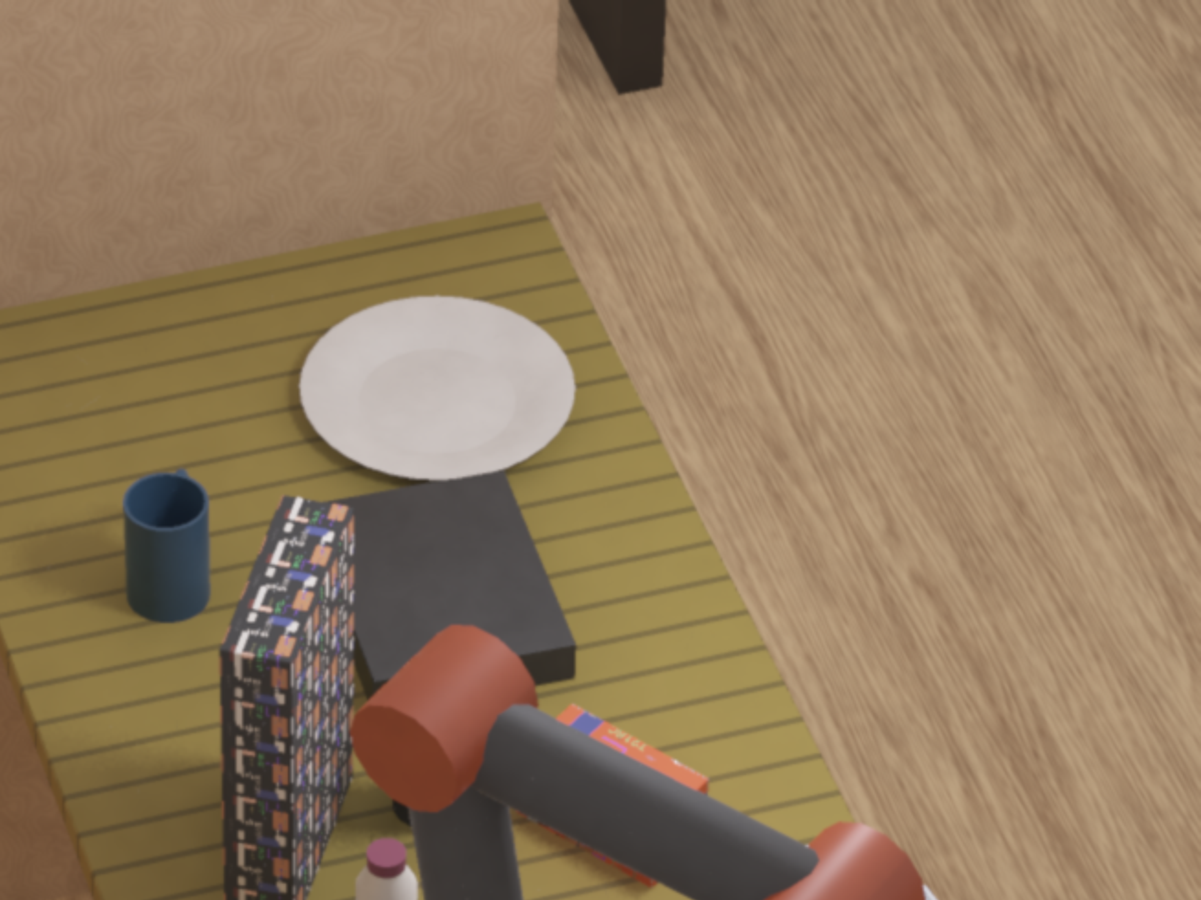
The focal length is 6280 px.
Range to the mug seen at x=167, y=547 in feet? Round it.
It's 16 feet away.

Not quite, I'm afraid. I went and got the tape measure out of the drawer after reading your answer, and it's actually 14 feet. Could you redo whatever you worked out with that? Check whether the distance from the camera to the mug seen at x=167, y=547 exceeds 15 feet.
No

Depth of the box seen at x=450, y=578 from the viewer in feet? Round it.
14 feet.

